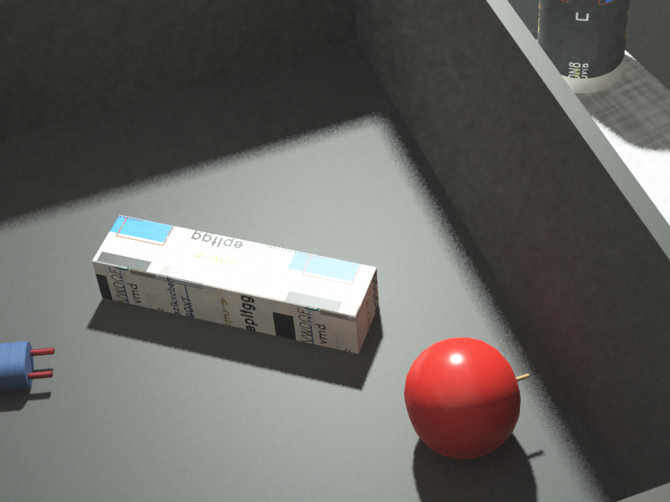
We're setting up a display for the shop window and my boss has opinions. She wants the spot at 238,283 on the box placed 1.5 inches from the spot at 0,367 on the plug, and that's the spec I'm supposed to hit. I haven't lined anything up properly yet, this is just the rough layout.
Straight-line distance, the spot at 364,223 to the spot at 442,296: 3.4 inches.
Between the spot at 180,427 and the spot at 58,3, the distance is 12.9 inches.
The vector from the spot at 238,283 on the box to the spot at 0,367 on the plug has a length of 6.2 inches.
